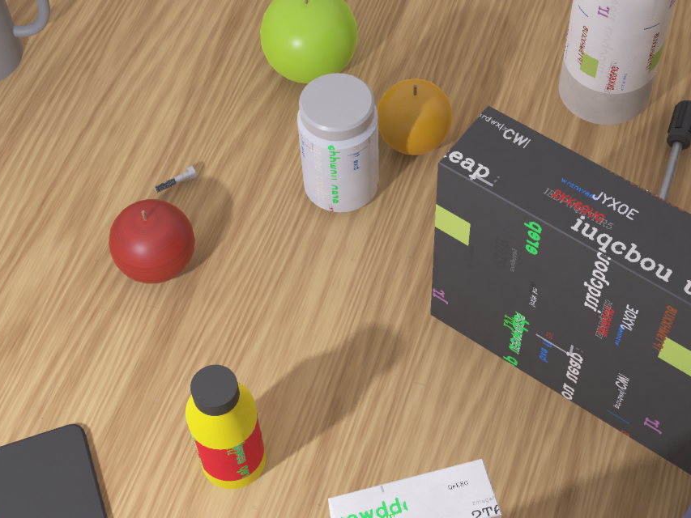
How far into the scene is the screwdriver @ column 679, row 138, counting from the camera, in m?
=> 1
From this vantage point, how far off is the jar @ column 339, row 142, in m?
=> 0.92
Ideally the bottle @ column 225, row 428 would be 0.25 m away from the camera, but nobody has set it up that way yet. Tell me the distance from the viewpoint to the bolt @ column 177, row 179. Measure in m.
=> 1.01
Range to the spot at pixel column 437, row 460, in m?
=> 0.88
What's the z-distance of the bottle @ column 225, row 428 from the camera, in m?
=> 0.8
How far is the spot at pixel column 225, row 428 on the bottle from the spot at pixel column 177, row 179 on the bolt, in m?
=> 0.28
